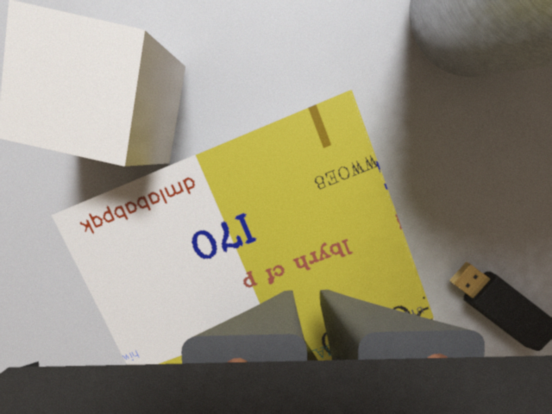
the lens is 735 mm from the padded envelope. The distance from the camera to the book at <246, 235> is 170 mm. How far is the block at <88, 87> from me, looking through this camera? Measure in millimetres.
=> 135 mm
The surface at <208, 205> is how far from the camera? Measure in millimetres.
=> 168 mm
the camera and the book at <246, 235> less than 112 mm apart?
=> No
